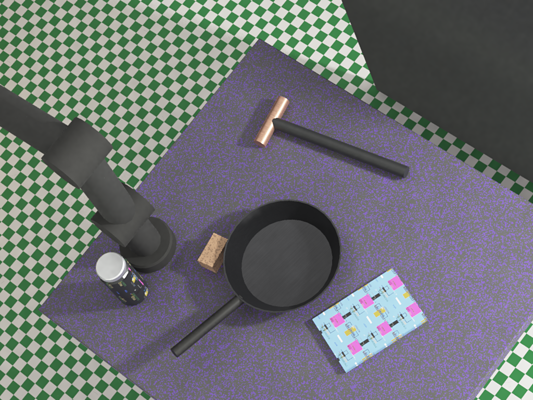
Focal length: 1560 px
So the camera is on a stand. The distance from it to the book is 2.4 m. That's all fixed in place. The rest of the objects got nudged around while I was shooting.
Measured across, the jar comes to 0.05 m.
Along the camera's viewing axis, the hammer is 2.53 m out.
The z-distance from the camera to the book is 2.4 m.
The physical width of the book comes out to 0.1 m.
